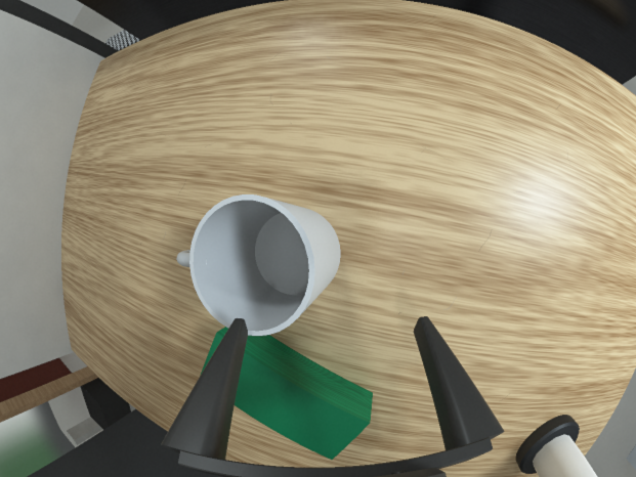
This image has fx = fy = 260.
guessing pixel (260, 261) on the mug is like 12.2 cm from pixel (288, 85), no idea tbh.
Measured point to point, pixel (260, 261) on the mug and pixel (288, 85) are 16.8 cm apart.
